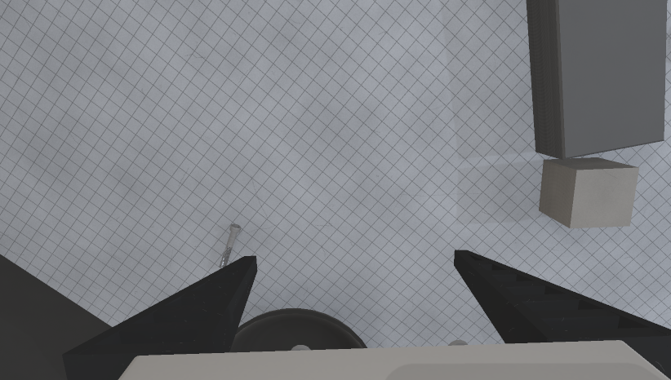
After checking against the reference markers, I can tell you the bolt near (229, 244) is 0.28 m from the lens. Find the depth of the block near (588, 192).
0.237 m

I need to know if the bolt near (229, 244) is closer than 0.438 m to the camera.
Yes

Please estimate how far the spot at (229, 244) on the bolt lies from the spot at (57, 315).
0.295 m

